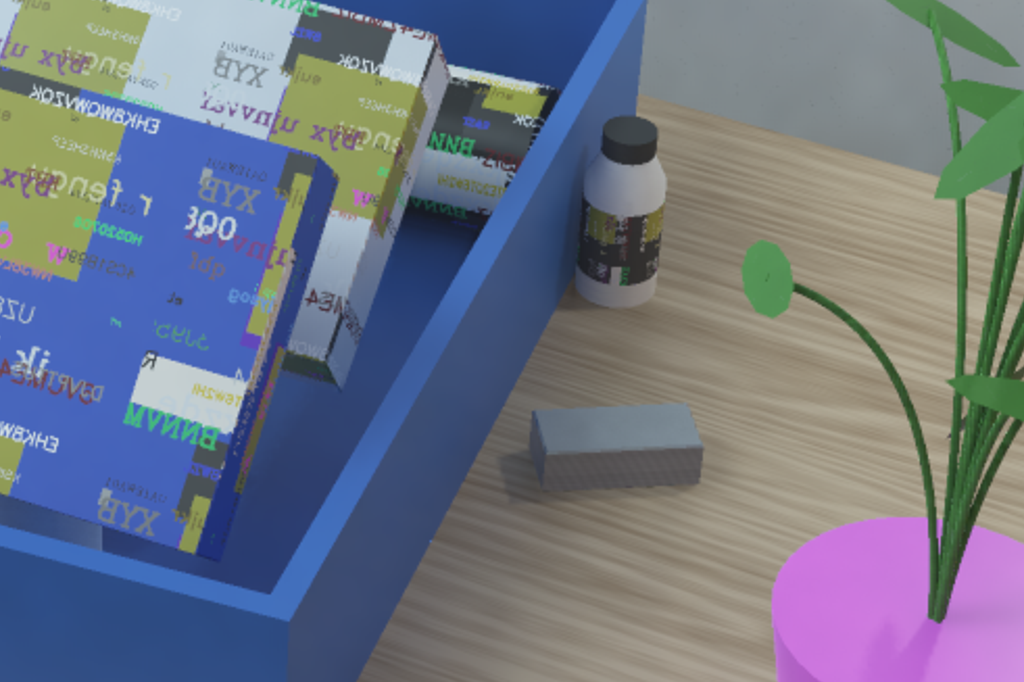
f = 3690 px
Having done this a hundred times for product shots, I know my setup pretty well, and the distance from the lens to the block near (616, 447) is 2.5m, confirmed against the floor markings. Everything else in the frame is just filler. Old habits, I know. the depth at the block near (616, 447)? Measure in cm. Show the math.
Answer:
Distance = 250.0 cm (from the question)
No estimate is needed, so the answer is 250.0 cm.
